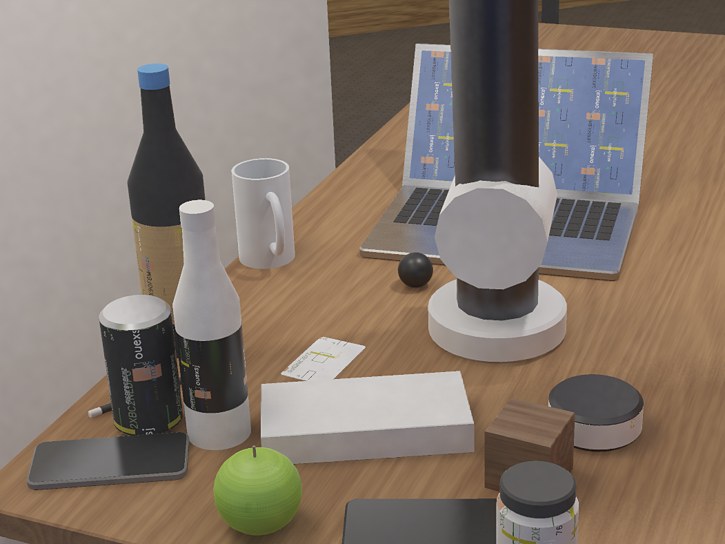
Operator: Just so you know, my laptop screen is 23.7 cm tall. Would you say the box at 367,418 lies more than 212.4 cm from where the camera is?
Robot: no
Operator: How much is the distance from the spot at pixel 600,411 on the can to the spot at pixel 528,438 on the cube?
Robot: 10.9 cm
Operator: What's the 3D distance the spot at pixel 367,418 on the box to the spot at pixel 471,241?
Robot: 21.5 cm
